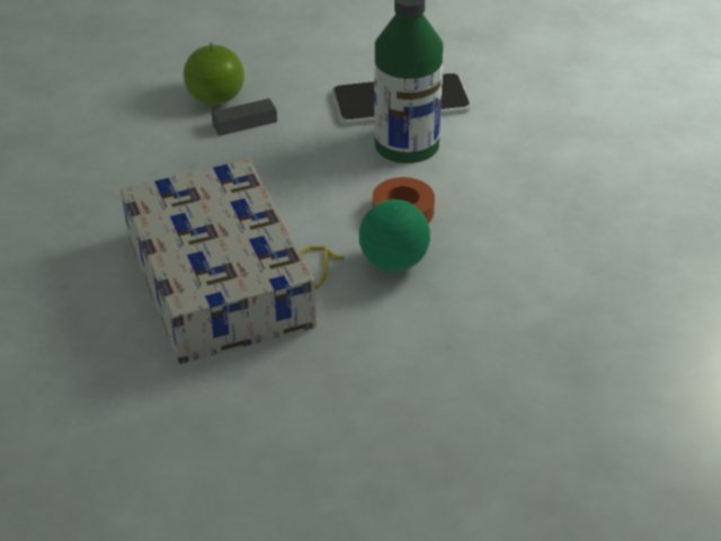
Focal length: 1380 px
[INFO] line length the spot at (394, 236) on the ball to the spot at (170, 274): 0.2 meters
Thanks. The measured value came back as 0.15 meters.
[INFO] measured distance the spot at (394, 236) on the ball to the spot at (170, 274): 0.15 meters
